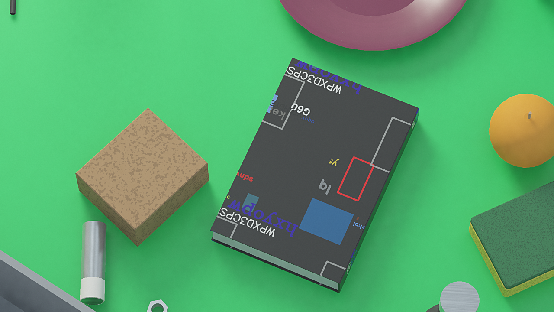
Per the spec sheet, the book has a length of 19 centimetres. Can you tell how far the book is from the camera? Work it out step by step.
True size ≈ 19.0 cm (your figure)
Edges: (272, 265), (355, 83)
Size in pixels = √((355 - 272)² + (265 - 83)²) = 200 px
Focal length ≈ 2480 px
Distance from the camera = focal length · true size / size in pixels = 2480 · 19.0 / 200 = 235.6 cm
